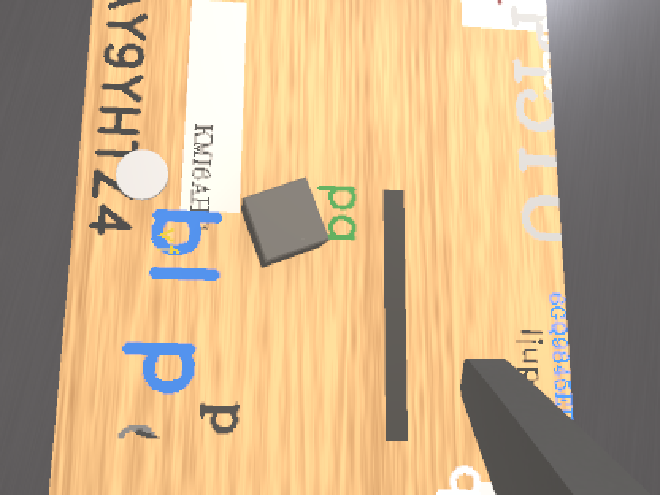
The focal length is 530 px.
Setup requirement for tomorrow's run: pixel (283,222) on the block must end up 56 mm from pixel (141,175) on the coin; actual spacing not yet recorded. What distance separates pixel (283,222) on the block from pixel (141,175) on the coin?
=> The distance is about 65 mm.
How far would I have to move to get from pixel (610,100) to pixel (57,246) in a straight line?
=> About 254 mm apart.
